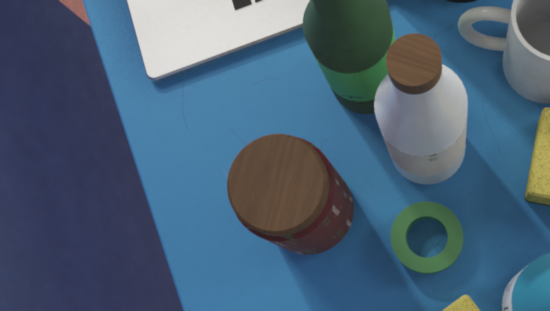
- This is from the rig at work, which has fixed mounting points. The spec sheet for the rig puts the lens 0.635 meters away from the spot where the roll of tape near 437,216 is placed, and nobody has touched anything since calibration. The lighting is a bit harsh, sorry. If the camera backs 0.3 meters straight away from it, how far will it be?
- 0.935 meters.
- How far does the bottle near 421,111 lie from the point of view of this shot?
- 0.491 meters.
